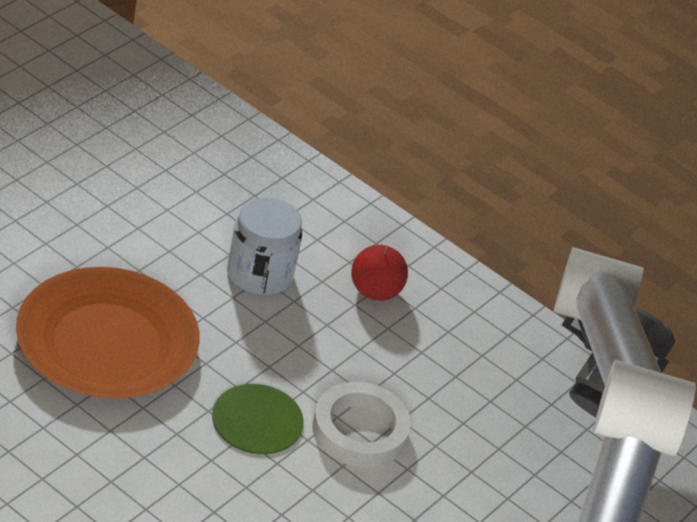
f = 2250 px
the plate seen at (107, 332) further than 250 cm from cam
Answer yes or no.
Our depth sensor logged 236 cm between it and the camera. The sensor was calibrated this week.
No
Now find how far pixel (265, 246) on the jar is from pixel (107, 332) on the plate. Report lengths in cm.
19
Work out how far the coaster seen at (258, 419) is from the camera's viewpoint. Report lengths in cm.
231
